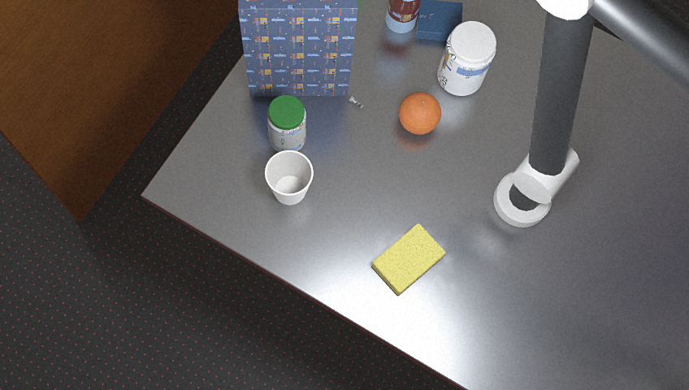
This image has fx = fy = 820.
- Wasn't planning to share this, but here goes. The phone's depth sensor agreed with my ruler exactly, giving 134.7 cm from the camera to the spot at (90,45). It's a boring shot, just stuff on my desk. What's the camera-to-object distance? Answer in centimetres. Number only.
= 134.7
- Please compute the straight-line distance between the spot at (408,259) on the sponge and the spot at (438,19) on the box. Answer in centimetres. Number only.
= 37.2
